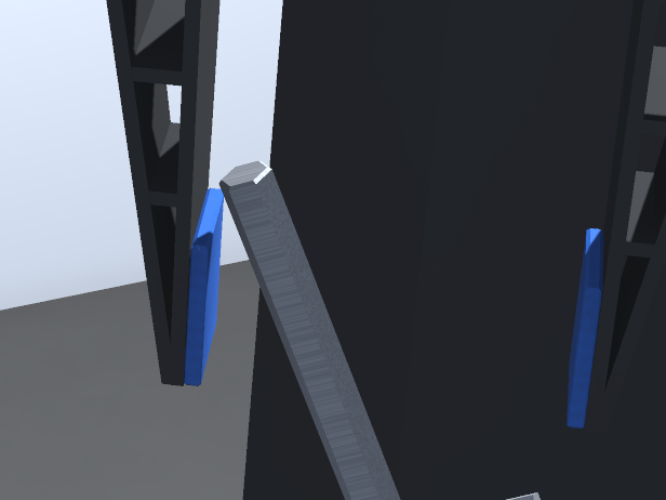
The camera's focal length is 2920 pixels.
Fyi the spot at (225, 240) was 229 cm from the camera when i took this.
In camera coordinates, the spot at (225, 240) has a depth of 229 cm.
